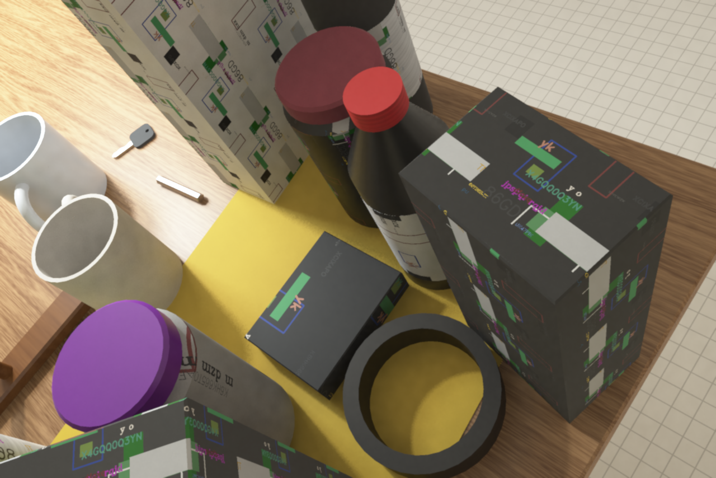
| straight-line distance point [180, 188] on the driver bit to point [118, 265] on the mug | 123 millimeters |
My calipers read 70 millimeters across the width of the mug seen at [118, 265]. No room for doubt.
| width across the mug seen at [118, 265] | 70 millimeters |
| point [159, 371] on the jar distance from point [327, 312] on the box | 151 millimeters |
